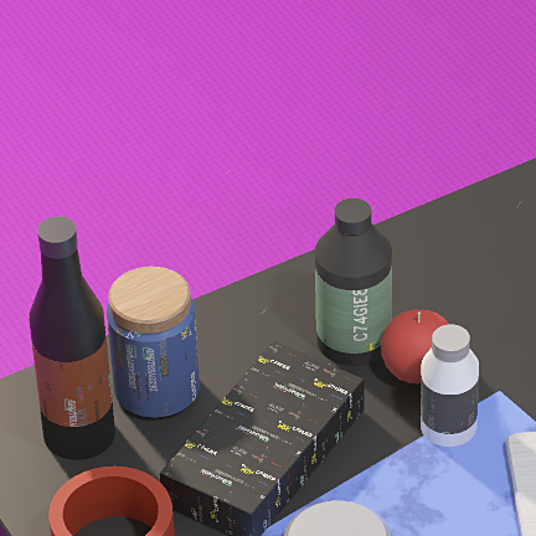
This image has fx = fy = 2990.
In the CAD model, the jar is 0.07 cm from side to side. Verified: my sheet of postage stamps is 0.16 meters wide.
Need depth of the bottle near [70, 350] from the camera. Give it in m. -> Approximately 2.37 meters
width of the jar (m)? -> 0.07 cm can't be right. It looks like about 0.07 meters.
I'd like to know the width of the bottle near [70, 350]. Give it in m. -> Approximately 0.06 meters
